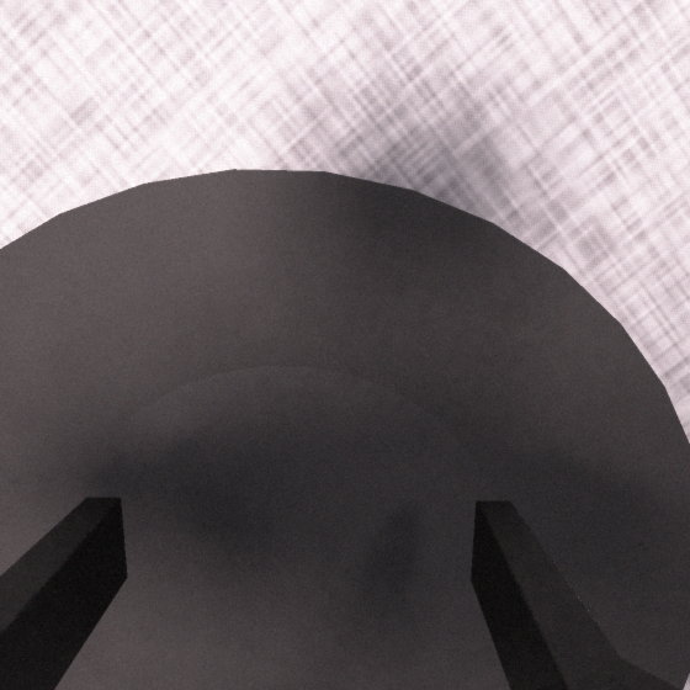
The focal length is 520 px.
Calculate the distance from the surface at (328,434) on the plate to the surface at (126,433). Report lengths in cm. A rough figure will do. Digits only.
6
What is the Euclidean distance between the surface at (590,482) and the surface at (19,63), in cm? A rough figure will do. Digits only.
20
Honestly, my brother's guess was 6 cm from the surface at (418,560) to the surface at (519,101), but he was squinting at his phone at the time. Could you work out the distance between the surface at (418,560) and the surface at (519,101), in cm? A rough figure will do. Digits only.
14
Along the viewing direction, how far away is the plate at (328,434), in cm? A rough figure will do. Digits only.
16
